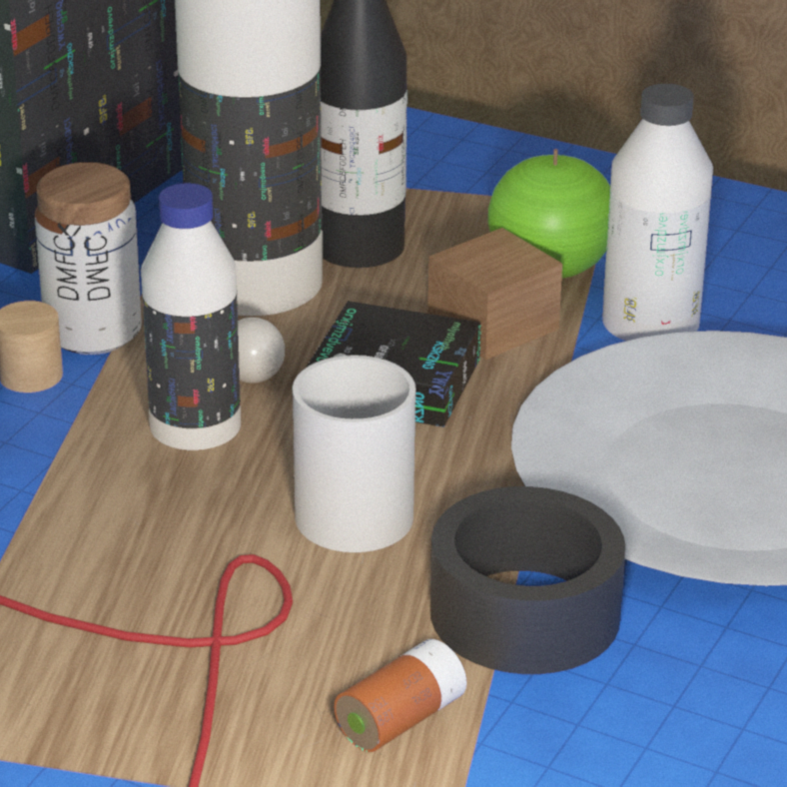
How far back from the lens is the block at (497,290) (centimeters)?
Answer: Close to 153 cm.
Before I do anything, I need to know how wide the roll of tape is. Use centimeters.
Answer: It measures about 10 cm.
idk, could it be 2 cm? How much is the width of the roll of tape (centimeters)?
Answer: Just about 10 cm.
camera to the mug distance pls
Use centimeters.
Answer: Estimated at 136 cm.
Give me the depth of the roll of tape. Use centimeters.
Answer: I'd estimate 127 cm.
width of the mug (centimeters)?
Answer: 7 cm, roughly.
